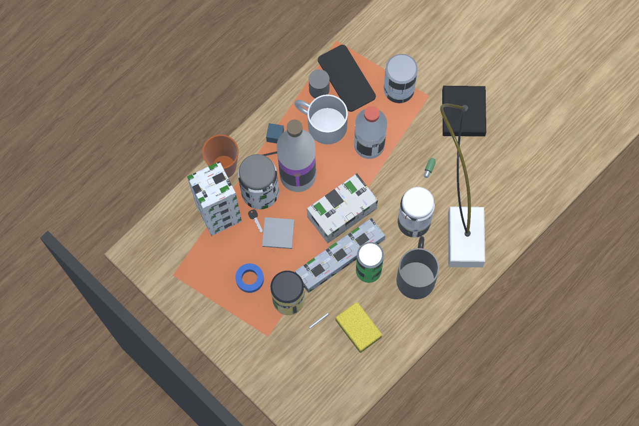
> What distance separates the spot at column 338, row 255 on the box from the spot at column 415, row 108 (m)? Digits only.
0.37
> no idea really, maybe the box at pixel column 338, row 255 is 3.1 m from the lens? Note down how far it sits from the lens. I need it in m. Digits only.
2.94
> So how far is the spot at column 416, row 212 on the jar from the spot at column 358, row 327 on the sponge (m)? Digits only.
0.27
